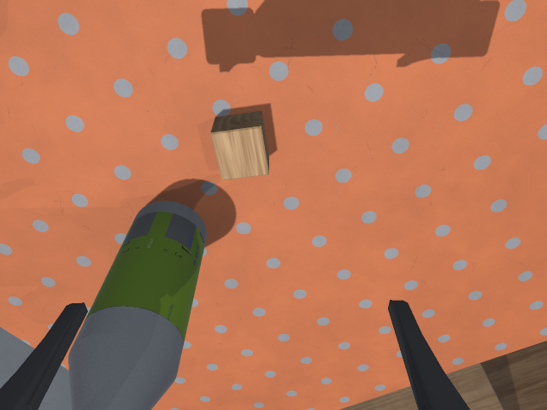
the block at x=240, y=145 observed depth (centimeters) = 25
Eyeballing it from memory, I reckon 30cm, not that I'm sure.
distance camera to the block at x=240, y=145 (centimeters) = 25
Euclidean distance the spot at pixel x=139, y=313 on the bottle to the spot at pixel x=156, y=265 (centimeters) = 4
